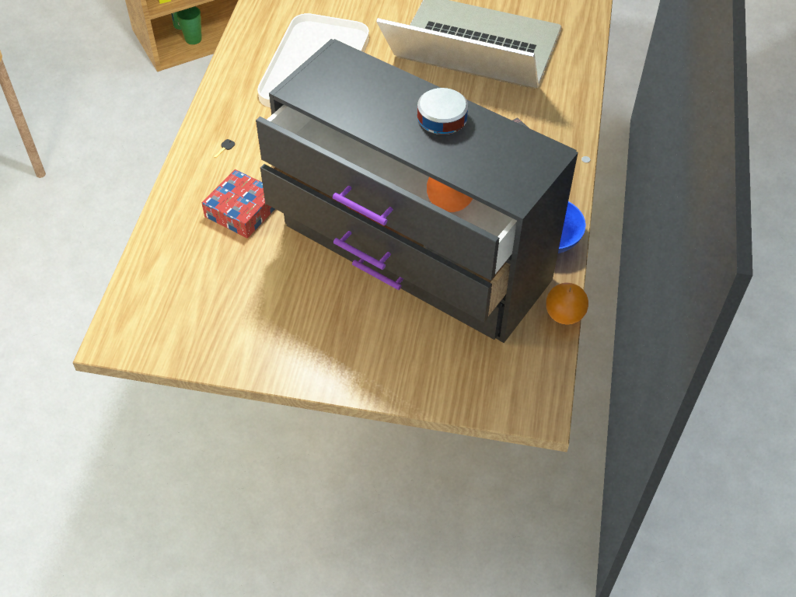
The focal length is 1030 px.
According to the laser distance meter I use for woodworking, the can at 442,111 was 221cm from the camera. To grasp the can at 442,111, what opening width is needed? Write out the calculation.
Depth ≈ 221.0 cm (given)
Edge pixels: (417, 111), (467, 111)
Size in pixels = 467 - 417 = 50 px
True size = depth · size in pixels / focal length = 221.0 · 50 / 1030 = 10.7 cm
